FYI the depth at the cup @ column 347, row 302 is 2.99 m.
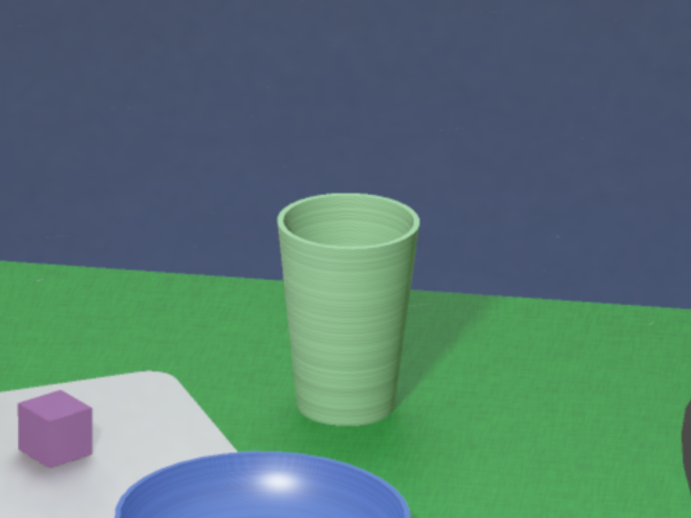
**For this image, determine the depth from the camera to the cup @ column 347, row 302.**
2.99 m.

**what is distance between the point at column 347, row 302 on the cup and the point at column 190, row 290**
0.23 m.

